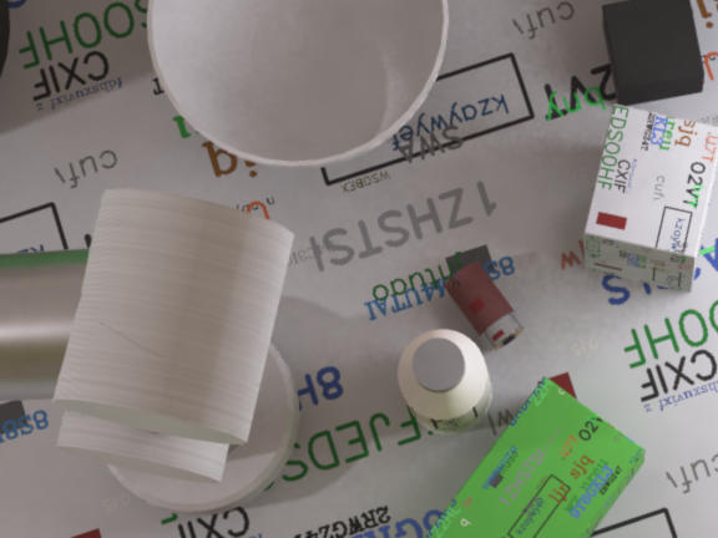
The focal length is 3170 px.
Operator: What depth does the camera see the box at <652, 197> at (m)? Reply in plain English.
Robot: The depth is 1.82 meters.
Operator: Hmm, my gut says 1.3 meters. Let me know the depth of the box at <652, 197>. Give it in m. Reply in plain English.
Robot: That's 1.82 meters.
